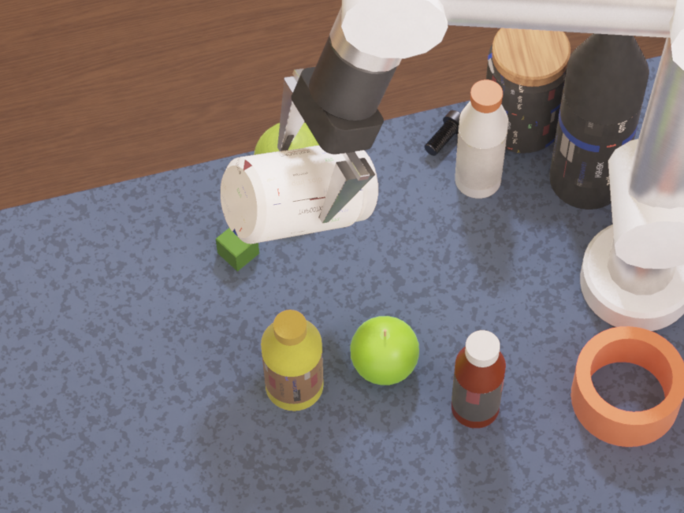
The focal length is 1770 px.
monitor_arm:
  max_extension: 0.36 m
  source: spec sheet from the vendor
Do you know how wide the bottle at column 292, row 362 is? around 0.05 m
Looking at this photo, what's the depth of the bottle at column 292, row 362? around 1.61 m
